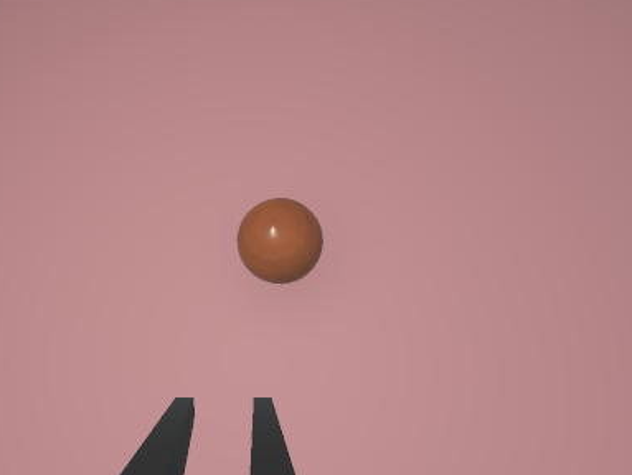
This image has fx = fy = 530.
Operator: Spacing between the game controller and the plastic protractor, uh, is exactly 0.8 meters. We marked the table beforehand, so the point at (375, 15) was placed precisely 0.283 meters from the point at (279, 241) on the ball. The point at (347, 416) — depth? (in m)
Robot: ~0.409 meters
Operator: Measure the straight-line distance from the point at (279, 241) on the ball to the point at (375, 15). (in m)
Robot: 0.283 meters
